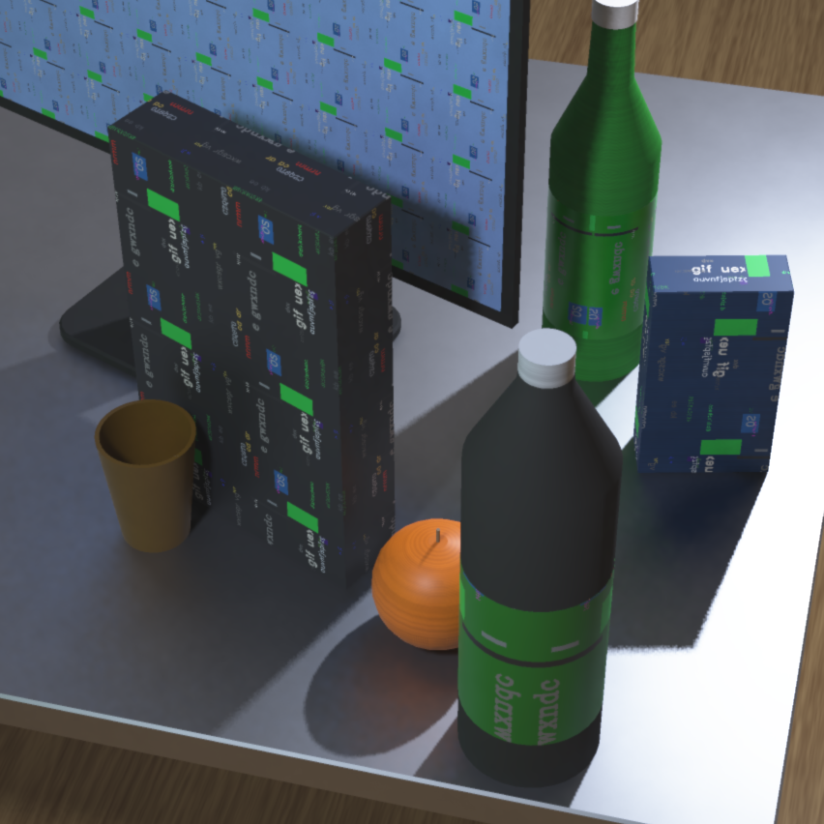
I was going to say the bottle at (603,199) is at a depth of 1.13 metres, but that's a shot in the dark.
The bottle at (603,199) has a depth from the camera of 1.48 metres.
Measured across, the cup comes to 0.06 metres.
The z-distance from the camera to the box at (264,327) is 1.34 metres.
